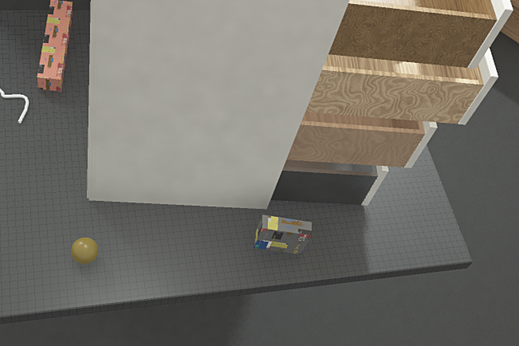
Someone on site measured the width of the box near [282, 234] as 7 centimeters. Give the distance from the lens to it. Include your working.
Real size = 7.0 cm (as stated)
Opposite edges: (256, 230), (309, 239)
Size in the image = √((309 − 256)² + (239 − 230)²) = 54 px
Focal length ≈ 750 px
Distance = focal length × real size / size in the image = 750 × 7.0 / 54 = 97.2 cm
